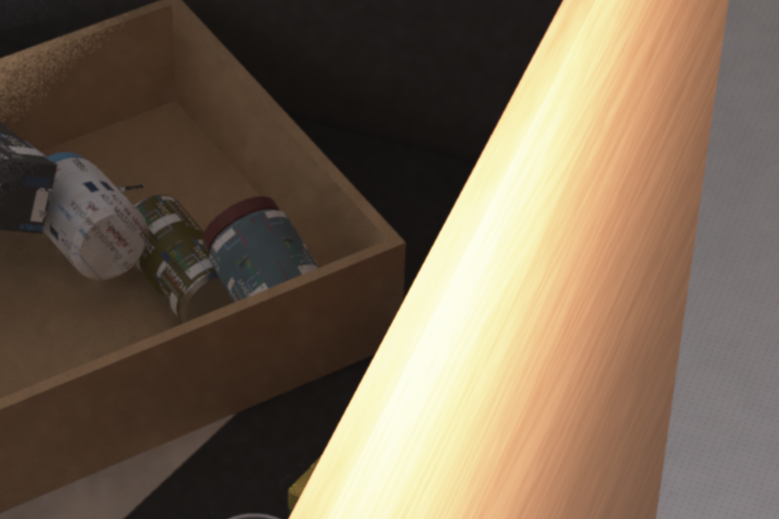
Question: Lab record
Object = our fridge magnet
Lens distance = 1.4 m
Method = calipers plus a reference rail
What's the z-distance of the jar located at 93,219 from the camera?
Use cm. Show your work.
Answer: True size: about 10.2 cm
Edges: (53, 182), (132, 266)
Size in the image = sqrt((132 - 53)^2 + (266 - 182)^2) = 115 px
Focal length: about 2780 px
Depth = focal length * true size / size in the image = 2780 * 10.2 / 115 = 246.6 cm
